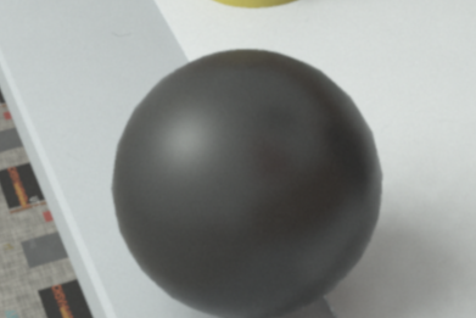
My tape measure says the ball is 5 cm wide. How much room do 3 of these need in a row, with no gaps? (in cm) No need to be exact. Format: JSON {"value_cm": 15}
